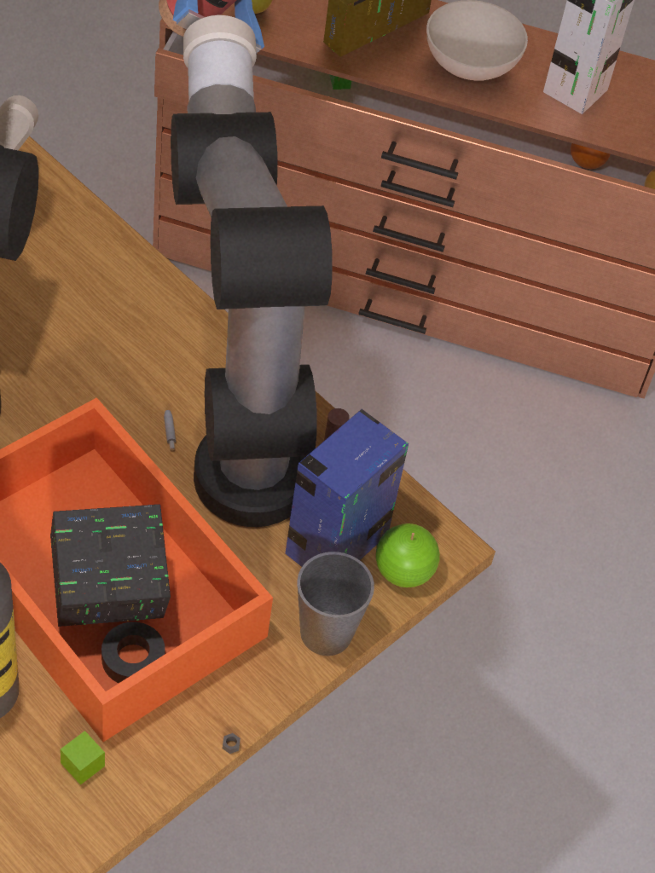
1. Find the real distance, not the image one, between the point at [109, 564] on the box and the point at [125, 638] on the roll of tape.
9 cm
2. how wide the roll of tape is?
6 cm
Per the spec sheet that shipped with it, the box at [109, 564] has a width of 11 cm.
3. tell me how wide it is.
11 cm
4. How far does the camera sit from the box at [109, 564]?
174 cm
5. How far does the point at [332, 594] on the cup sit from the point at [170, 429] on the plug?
28 cm
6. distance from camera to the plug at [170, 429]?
197 cm
